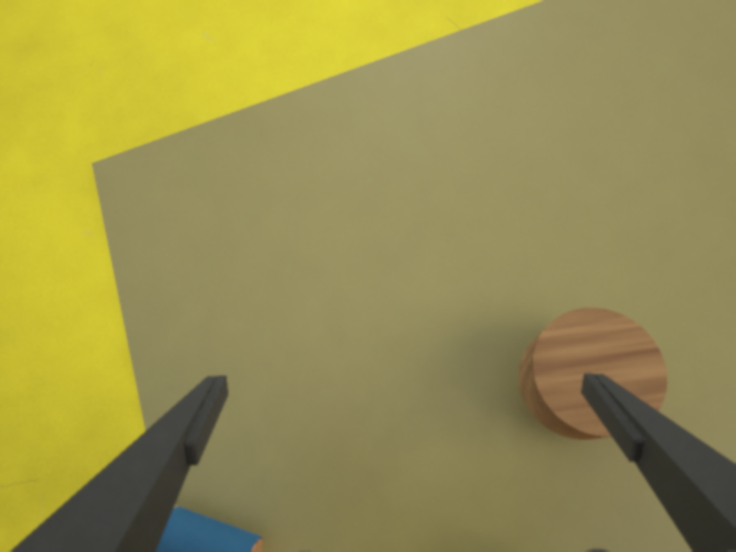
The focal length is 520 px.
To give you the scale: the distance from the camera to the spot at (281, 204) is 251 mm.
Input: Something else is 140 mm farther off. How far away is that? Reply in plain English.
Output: That comes to 391 mm.
